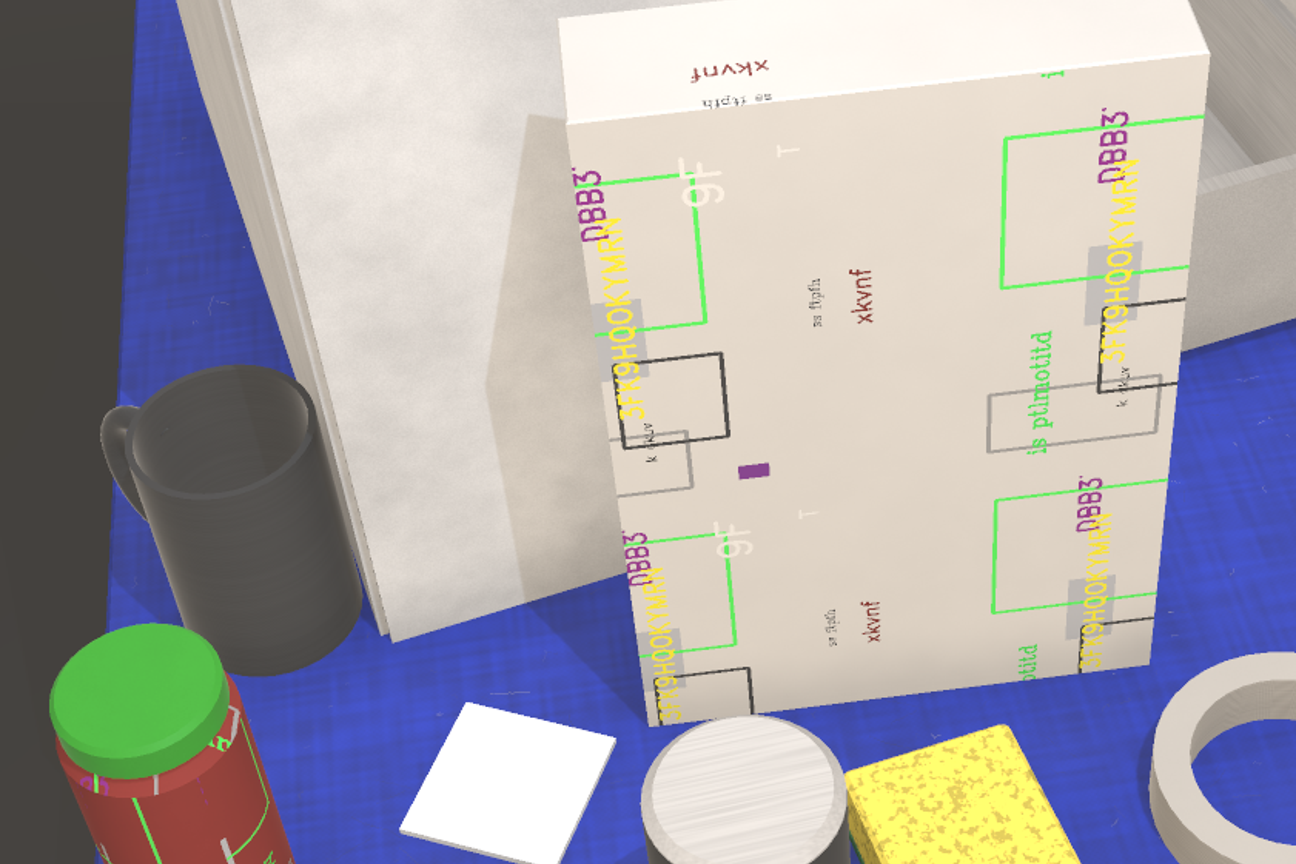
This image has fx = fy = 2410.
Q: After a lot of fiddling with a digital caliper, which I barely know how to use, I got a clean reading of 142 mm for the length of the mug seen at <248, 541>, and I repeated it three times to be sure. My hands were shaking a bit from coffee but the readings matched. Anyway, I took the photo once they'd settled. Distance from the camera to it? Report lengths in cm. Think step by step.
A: Real size = 14.2 cm (your figure)
Edge pixels: (184, 376), (315, 661)
Apparent size = sqrt((315 - 184)**2 + (661 - 376)**2) = 314 px
Distance from the camera = focal length * real size / apparent size = 2410 * 14.2 / 314 = 109.0 cm
